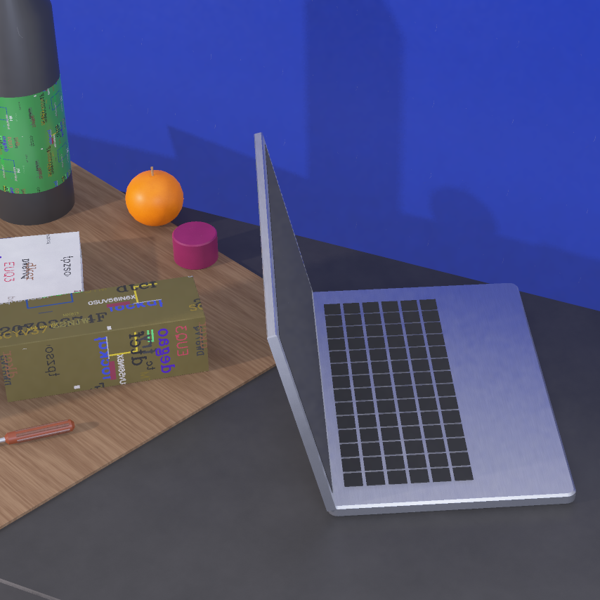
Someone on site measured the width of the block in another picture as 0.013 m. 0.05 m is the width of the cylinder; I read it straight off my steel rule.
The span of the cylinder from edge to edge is 0.05 m.
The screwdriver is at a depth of 1.57 m.
